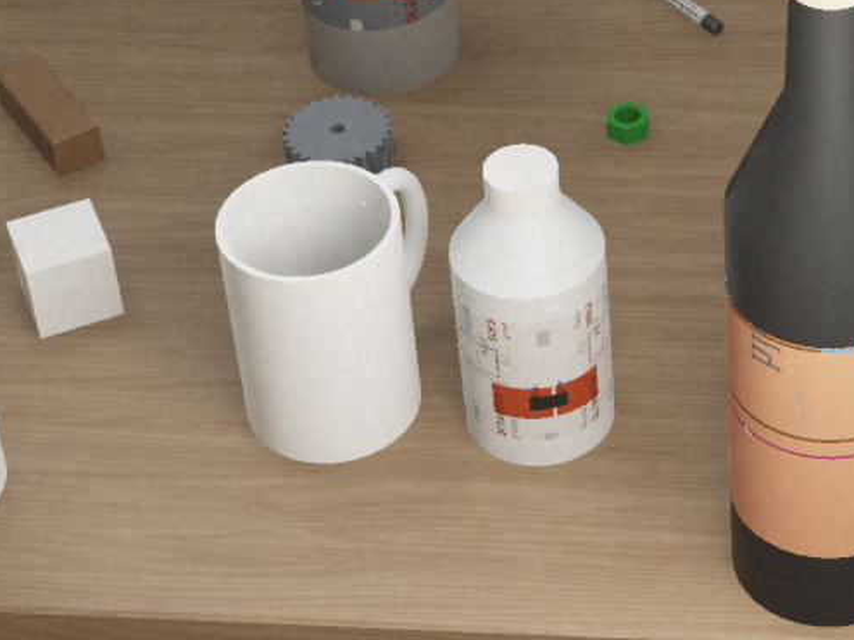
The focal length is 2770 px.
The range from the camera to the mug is 1.123 meters.
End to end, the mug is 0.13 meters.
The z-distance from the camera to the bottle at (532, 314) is 1.133 meters.
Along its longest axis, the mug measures 0.13 meters.
